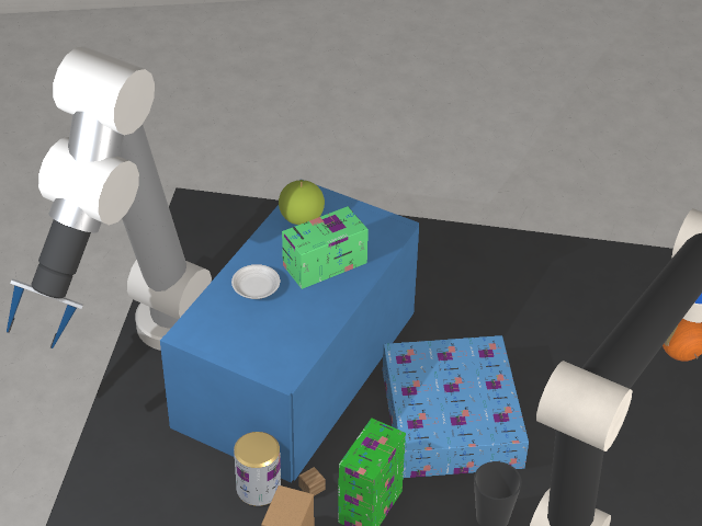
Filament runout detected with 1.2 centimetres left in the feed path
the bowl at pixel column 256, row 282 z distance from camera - 245 centimetres
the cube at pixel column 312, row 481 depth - 239 centimetres
